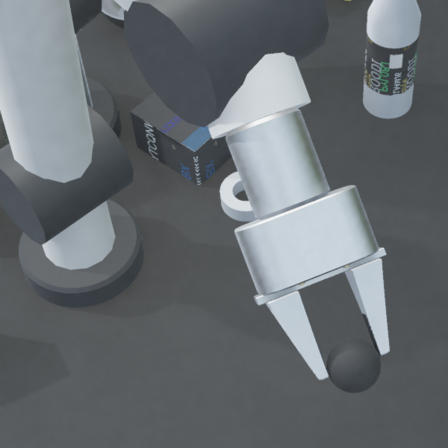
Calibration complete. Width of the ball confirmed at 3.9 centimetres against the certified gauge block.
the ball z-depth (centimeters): 74.8
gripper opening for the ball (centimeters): 3.9
